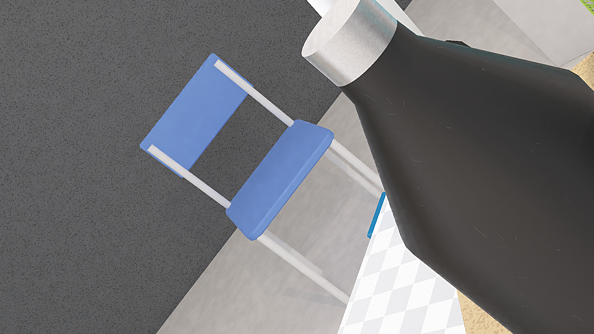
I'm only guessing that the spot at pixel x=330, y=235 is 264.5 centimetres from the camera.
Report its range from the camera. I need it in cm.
Roughly 297.2 centimetres from the viewpoint.
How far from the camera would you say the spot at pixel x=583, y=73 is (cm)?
Depth: 51.8 centimetres.
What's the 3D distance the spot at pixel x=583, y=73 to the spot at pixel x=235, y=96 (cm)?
roughly 215.8 centimetres
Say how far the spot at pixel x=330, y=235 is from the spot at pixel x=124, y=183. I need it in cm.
It comes to 128.6 centimetres.
